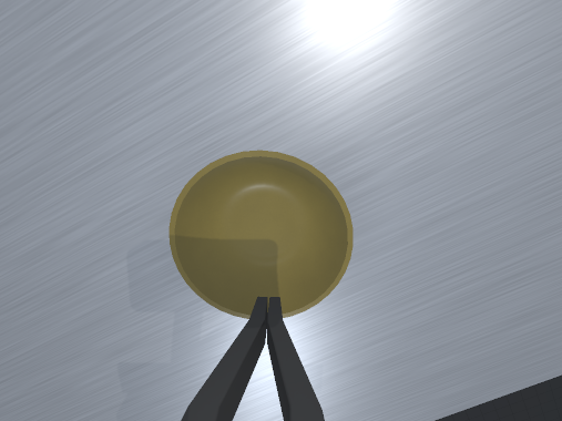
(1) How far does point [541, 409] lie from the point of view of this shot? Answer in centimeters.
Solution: I'd say 109.2 cm.
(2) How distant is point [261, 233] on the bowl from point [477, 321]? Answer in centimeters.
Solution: They're about 17 cm apart.
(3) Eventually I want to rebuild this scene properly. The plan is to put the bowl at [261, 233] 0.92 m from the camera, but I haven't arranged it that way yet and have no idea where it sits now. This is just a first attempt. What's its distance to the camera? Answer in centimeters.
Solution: Somewhere near 17.8 cm.
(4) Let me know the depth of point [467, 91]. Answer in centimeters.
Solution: Estimated at 15.5 cm.
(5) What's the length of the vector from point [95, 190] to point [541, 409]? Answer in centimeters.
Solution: They're about 168.3 cm apart.
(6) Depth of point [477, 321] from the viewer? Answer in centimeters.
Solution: Maybe 20 cm.
